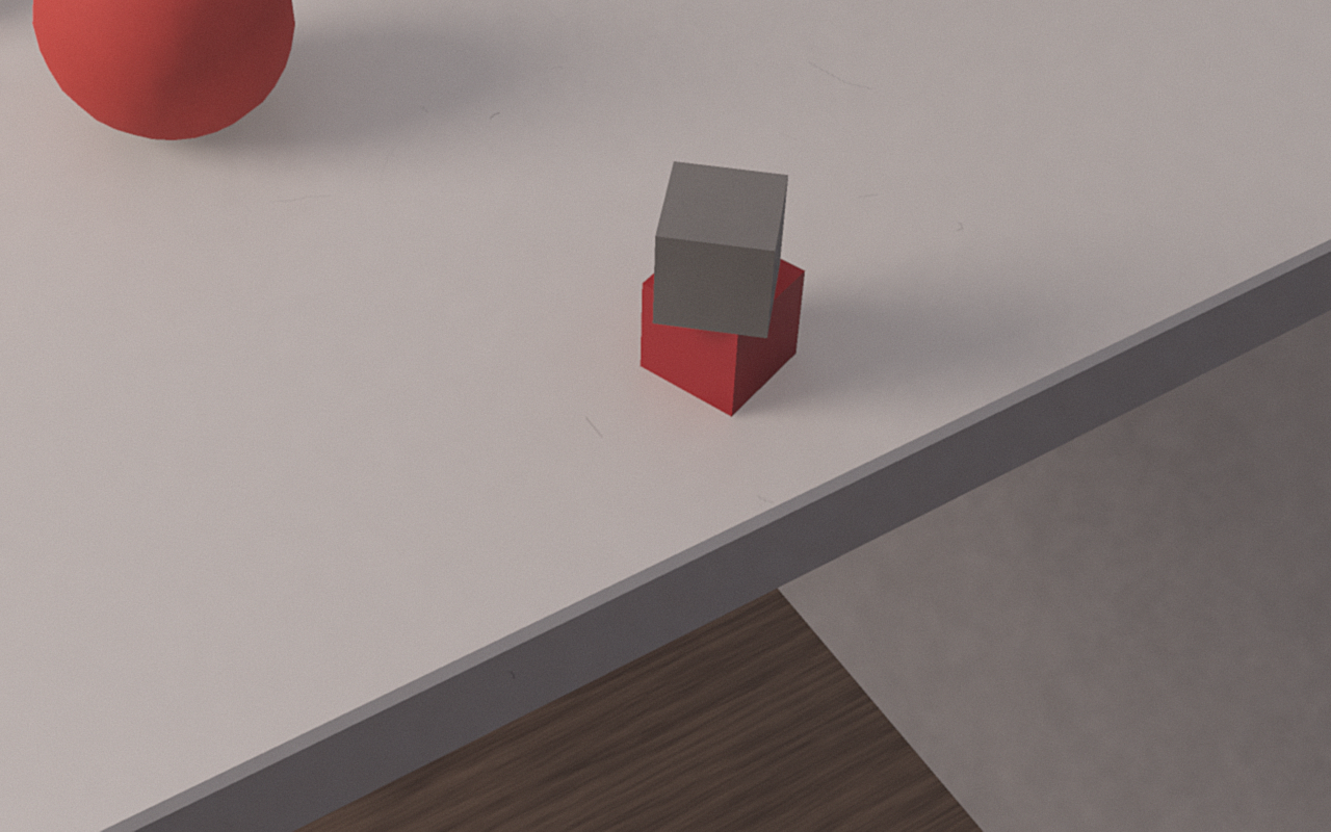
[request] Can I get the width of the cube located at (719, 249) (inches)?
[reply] 1 inch
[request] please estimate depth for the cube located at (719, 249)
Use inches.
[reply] 15.2 inches
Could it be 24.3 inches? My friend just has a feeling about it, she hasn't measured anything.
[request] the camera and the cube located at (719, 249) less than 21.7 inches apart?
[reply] Yes
